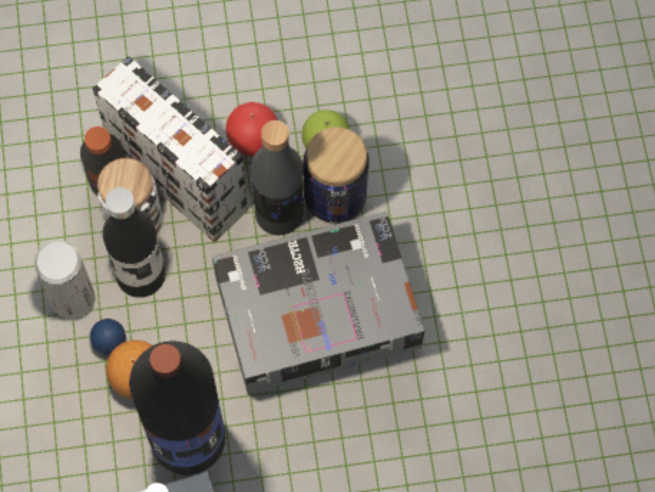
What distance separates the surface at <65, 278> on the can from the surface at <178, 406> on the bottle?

Around 26cm.

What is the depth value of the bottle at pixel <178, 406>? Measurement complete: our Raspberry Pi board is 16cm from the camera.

Around 165cm.

